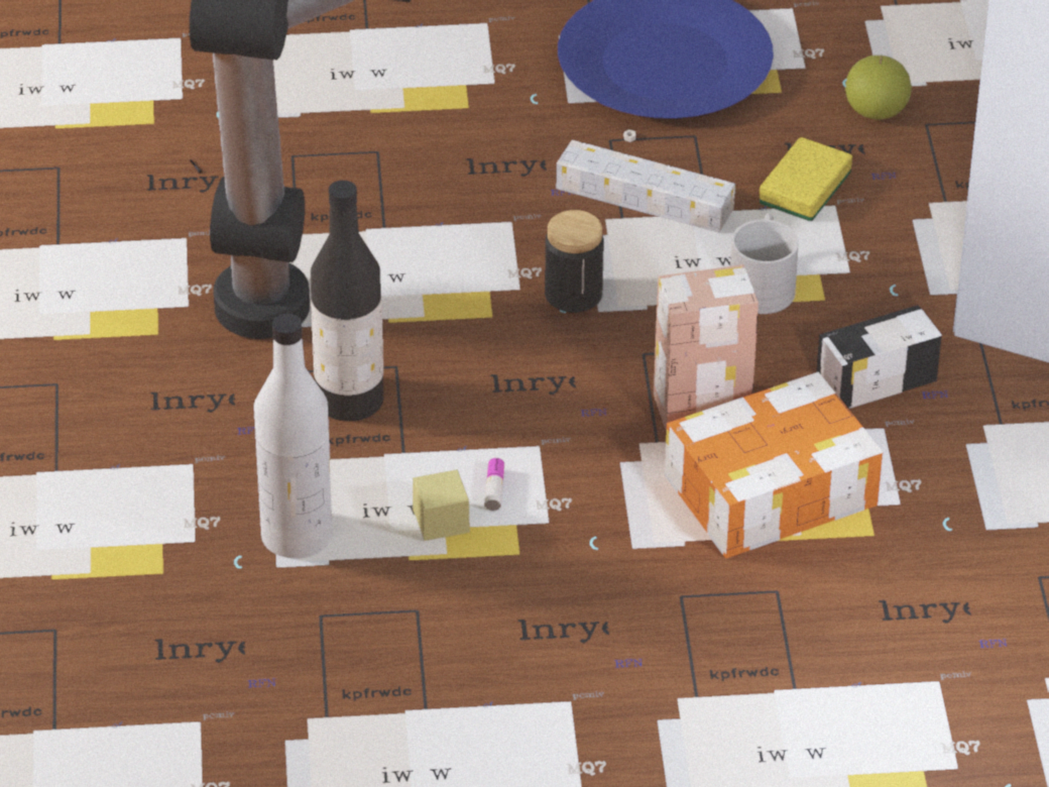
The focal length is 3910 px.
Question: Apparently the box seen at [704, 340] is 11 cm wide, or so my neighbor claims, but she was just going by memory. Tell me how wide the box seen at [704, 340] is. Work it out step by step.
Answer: Distance: about 421.7 cm
Edges: (656, 346), (755, 350)
Apparent span = sqrt((755 - 656)^2 + (350 - 346)^2) = 99 px
Physical span = distance * apparent span / focal length = 421.7 * 99 / 3910 = 10.7 cm
